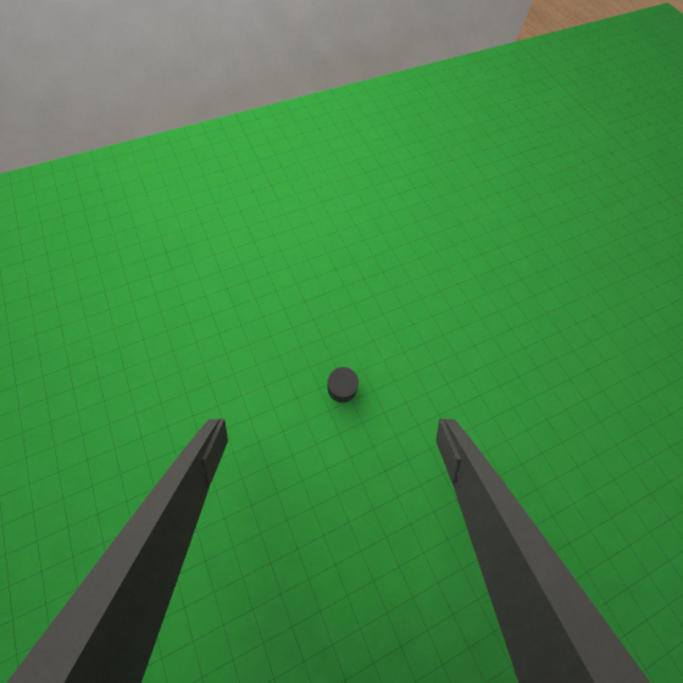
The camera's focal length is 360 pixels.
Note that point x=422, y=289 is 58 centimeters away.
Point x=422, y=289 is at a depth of 58 centimeters.
